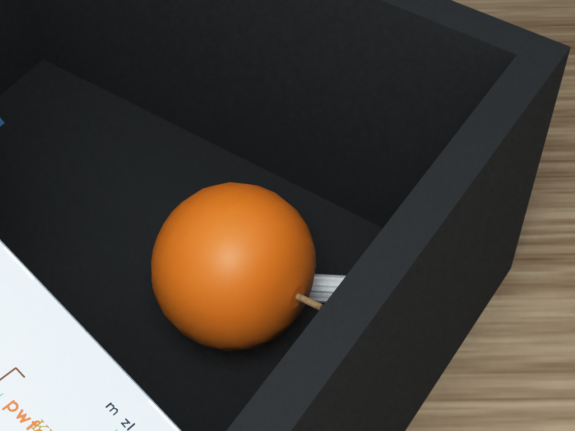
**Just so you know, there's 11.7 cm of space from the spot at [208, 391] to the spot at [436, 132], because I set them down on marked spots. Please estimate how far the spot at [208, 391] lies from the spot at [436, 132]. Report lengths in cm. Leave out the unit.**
11.7

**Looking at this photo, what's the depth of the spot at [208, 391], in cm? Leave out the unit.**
34

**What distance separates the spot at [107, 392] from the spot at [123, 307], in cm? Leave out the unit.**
15.8

